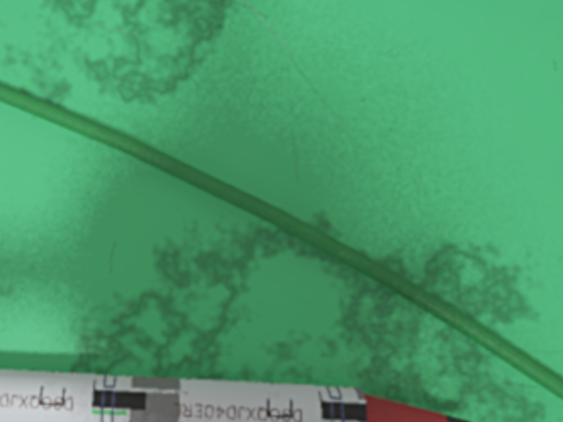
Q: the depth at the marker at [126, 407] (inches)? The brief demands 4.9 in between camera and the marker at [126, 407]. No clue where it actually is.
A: Roughly 6.2 in.
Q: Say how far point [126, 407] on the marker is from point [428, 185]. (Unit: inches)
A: Roughly 3.6 in.
